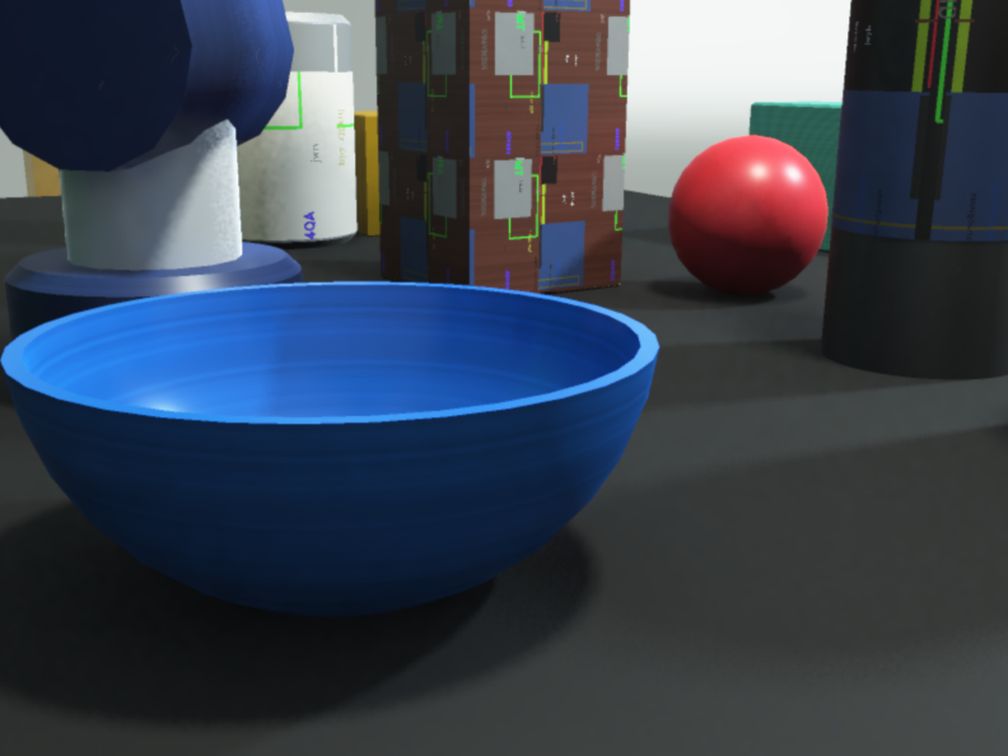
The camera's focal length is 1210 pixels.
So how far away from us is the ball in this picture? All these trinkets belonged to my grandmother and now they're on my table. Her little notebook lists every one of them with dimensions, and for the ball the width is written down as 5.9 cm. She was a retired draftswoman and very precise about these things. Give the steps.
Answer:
Real size ≈ 5.9 cm (given)
Opposite edges: (690, 272), (804, 158)
Size in the image = √((804 − 690)² + (272 − 158)²) = 161 px
Depth = focal length × real size / size in the image = 1210 × 5.9 / 161 = 44.3 cm
